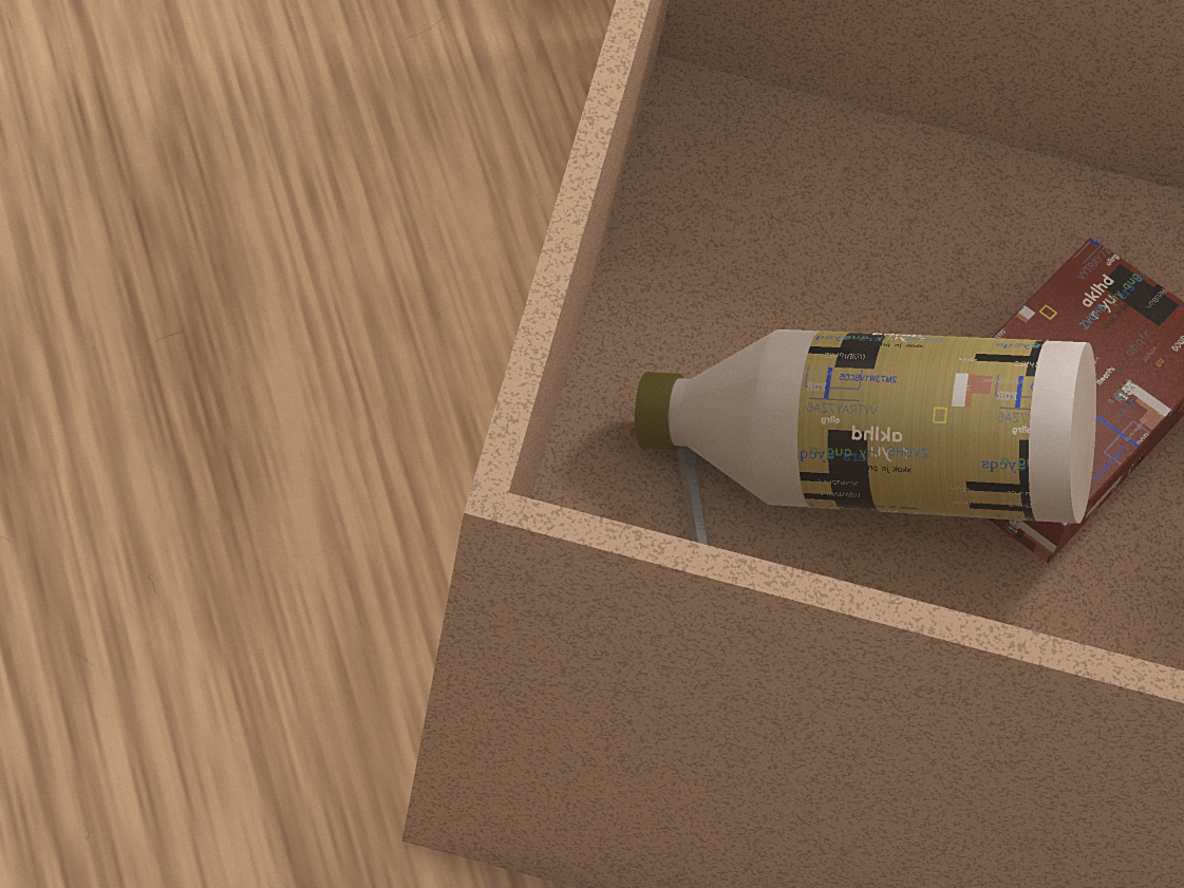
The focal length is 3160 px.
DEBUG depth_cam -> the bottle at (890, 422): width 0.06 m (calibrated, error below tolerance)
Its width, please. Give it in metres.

0.06

